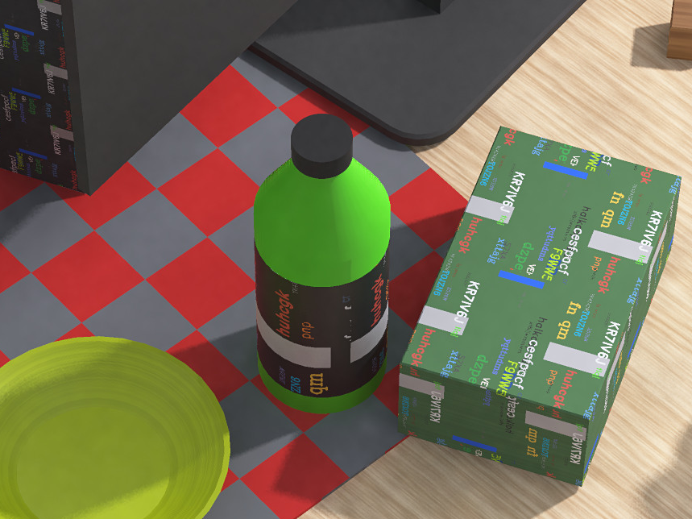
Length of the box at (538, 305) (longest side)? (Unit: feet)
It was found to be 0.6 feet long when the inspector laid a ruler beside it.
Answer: You said it's 0.6 feet.
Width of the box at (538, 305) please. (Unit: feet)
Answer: 0.4 feet wide.
